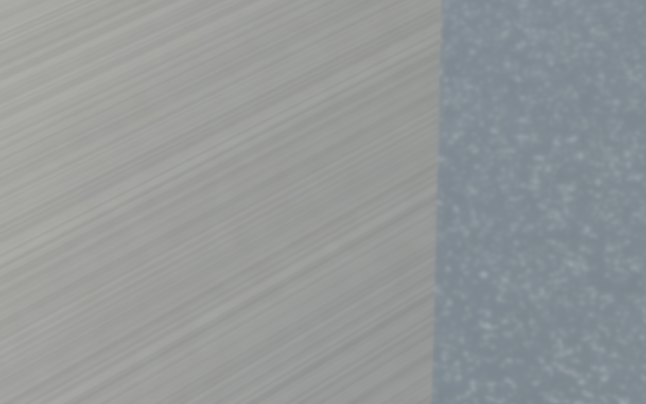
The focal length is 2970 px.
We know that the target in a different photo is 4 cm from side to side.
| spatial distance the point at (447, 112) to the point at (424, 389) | 307.5 cm |
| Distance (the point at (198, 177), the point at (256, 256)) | 3.7 cm |
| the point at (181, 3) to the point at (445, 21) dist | 346.3 cm |
